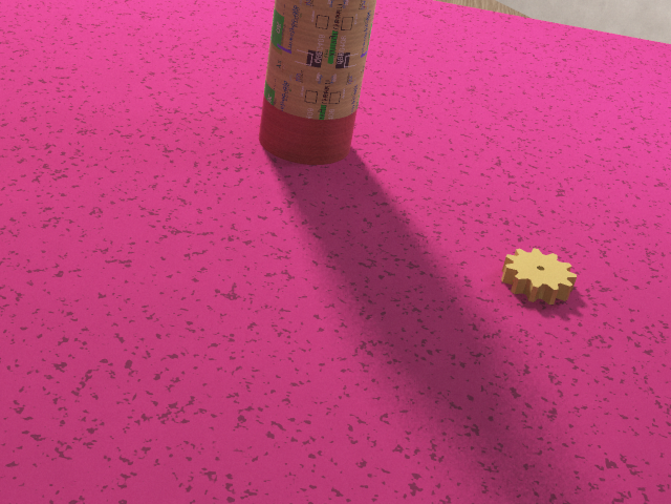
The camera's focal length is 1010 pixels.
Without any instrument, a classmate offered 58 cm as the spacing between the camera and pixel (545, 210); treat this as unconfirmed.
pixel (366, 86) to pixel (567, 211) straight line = 24 cm.
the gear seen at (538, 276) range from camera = 69 cm.
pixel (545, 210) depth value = 79 cm.
